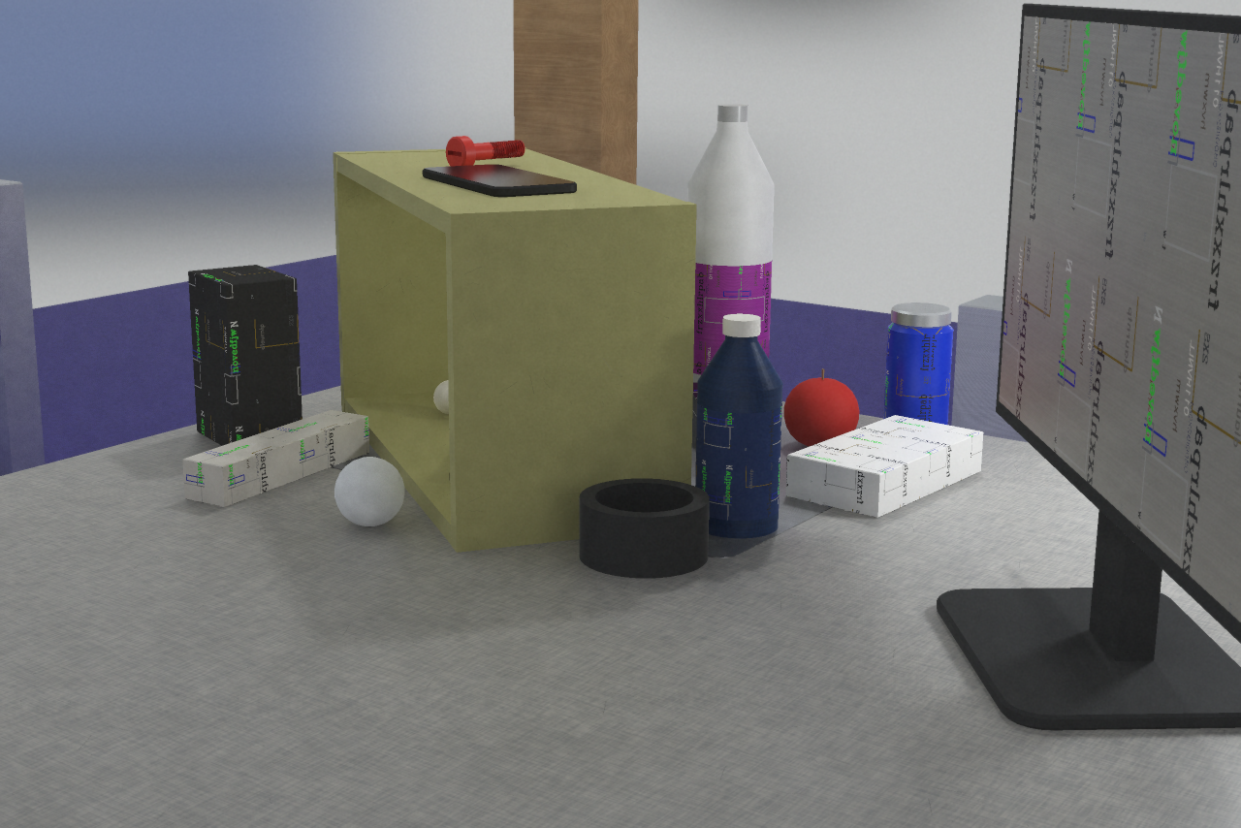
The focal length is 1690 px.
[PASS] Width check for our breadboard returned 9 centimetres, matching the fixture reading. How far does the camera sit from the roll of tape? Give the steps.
Physical span ≈ 9.8 cm
Endpoints: (579, 528), (708, 528)
Span in pixels = 708 − 579 = 129 px
Depth = focal length × physical span / span in pixels = 1690 × 9.8 / 129 = 128.4 cm
